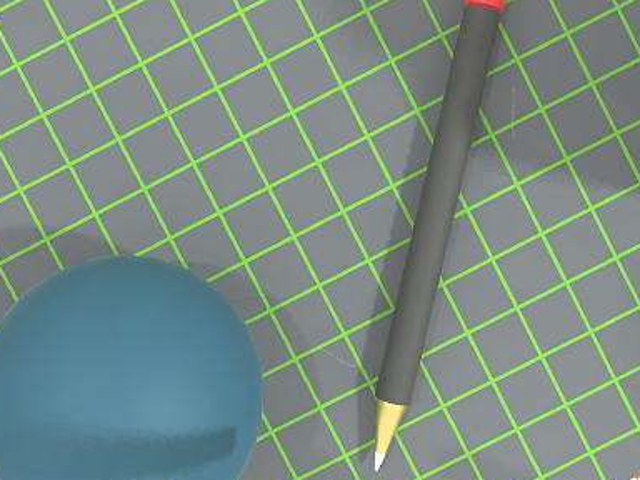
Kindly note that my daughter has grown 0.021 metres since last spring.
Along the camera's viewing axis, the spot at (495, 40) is 0.23 metres out.
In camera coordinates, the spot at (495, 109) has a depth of 0.232 metres.
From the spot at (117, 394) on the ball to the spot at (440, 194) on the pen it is 0.099 metres.
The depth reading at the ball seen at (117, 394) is 0.171 metres.
